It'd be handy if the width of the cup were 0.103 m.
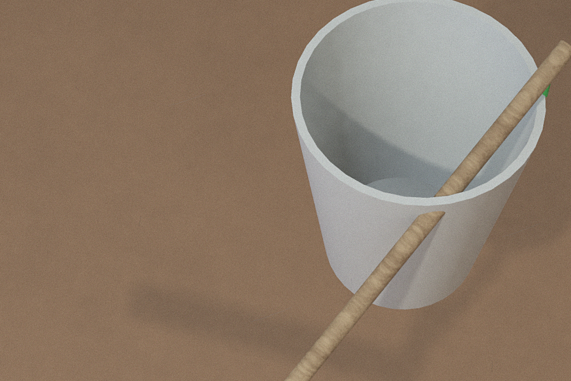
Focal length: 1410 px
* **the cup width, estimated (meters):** 0.083
